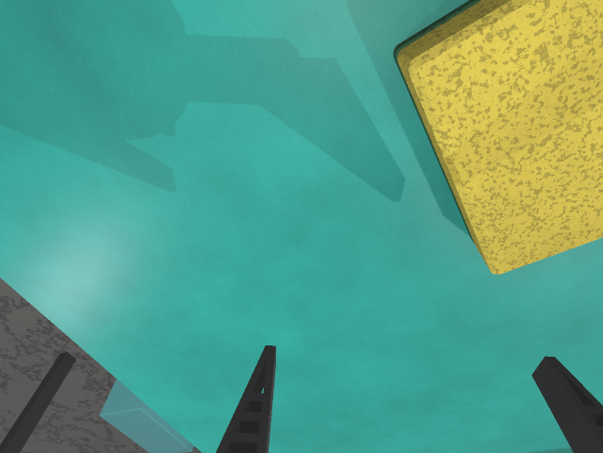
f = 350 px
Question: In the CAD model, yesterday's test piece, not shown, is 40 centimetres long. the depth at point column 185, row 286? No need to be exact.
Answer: 17 centimetres

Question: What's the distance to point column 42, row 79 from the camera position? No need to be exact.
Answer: 12 centimetres

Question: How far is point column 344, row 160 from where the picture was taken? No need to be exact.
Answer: 13 centimetres

